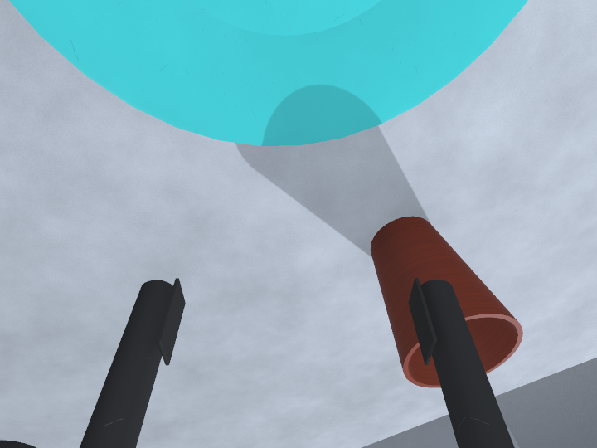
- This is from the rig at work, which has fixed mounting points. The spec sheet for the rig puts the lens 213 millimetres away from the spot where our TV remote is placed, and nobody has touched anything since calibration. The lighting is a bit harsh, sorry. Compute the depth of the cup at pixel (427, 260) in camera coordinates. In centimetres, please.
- approximately 26.5 centimetres
